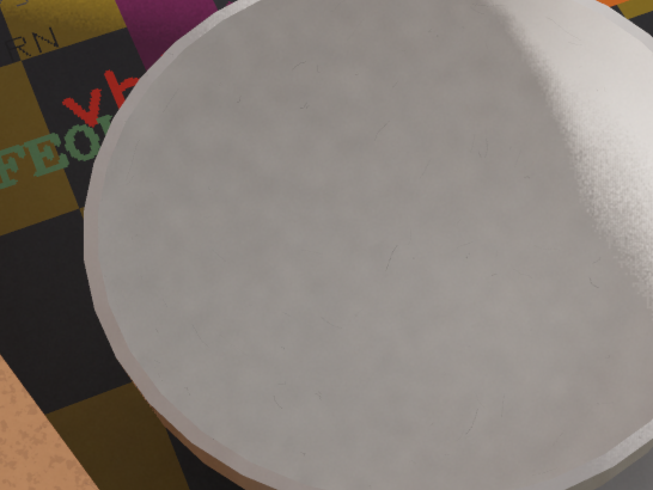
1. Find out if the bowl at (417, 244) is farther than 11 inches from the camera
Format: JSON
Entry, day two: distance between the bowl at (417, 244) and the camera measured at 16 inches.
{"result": true}
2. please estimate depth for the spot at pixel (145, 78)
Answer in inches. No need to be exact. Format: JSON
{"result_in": 14}
